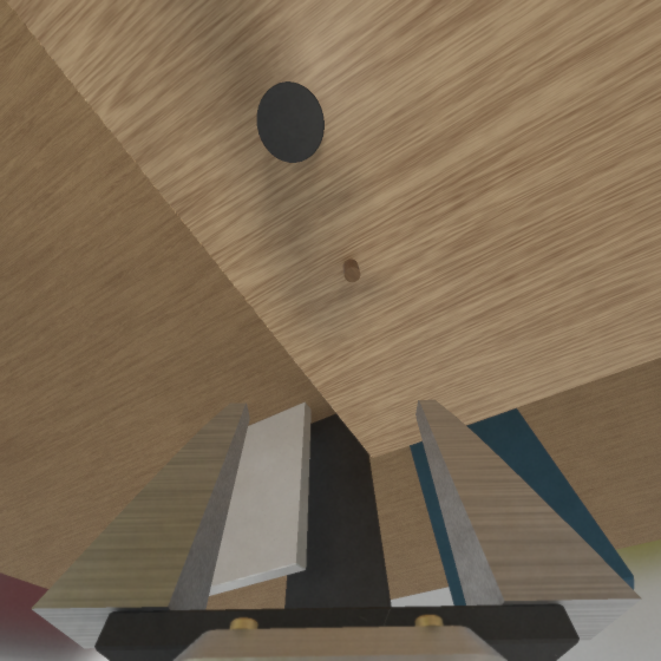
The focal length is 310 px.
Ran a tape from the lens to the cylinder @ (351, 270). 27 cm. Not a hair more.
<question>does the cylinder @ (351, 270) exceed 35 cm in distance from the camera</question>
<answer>No</answer>
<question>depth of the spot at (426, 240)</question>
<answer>About 27.7 cm</answer>
